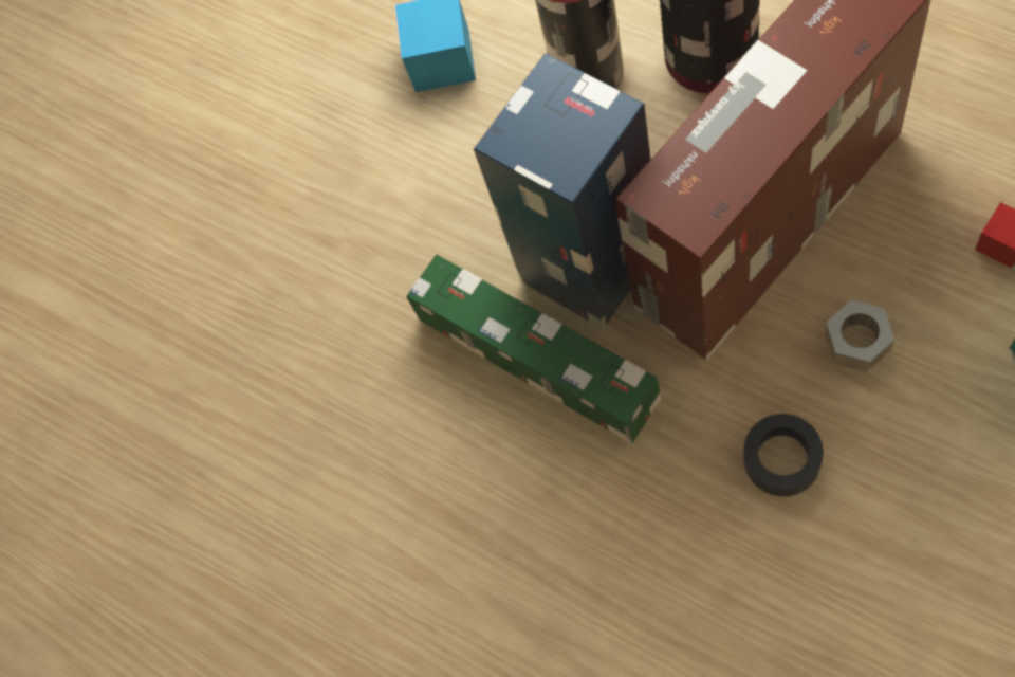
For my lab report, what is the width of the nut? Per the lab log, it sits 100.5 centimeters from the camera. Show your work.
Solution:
Depth = 100.5 cm (your figure)
Opposite edges: (826, 327), (893, 344)
Size in pixels = √((893 - 826)² + (344 - 327)²) = 69 px
Focal length ≈ 1350 px
Physical size = depth × size in pixels / focal length = 100.5 × 69 / 1350 = 5.1 cm
